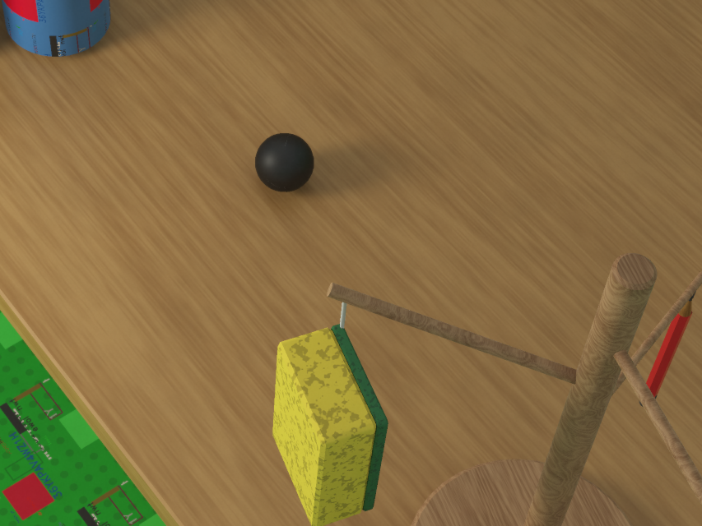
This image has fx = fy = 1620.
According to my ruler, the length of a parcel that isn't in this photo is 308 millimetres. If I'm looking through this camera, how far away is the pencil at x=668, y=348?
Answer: Around 967 millimetres
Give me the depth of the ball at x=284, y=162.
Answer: Around 1151 millimetres
